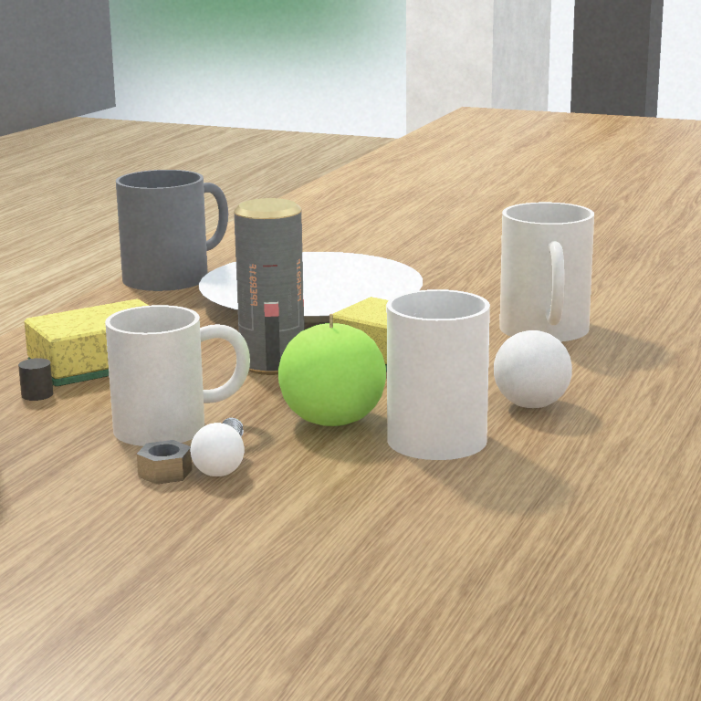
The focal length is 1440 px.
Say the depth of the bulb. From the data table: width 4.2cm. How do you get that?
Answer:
Actual span = 4.2 cm (from the question)
Edges: (191, 447), (243, 447)
Span in pixels = 243 - 191 = 52 px
Distance = focal length · actual span / span in pixels = 1440 · 4.2 / 52 = 116.3 cm
